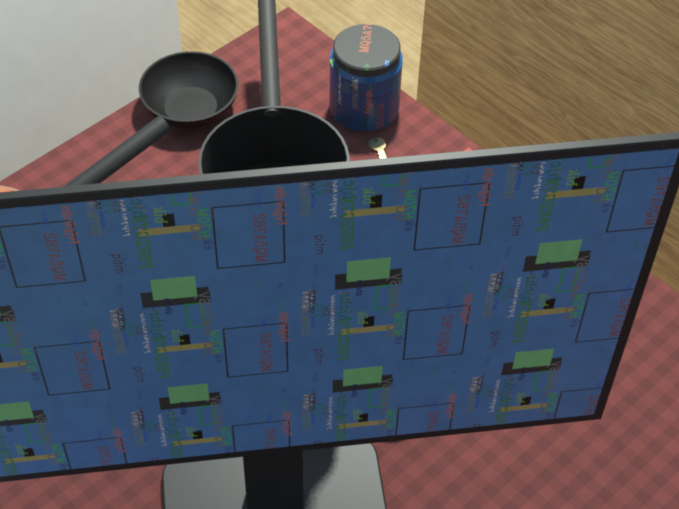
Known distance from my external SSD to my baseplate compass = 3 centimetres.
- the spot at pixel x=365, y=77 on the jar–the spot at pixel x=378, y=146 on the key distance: 10 centimetres
